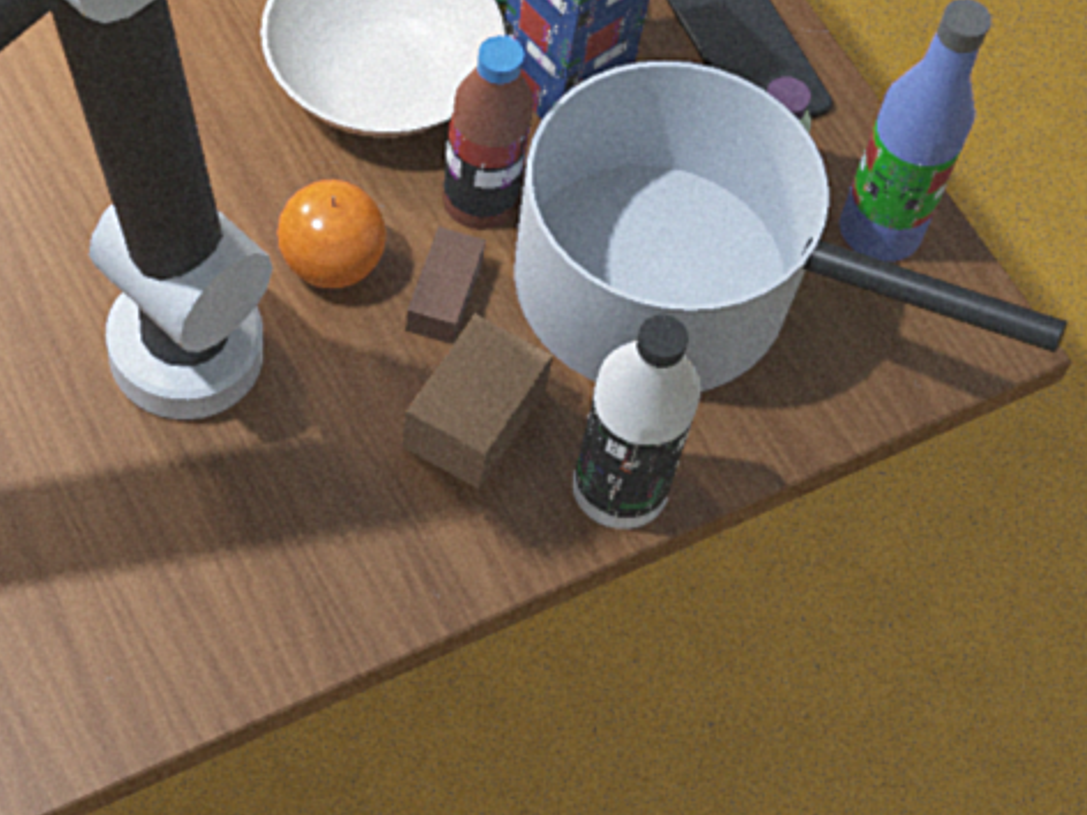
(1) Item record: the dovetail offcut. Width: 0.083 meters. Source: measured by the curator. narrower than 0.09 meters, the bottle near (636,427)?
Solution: yes
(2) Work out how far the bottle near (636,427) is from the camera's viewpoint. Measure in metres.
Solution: 1.44 meters
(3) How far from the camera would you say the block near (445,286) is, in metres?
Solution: 1.6 meters
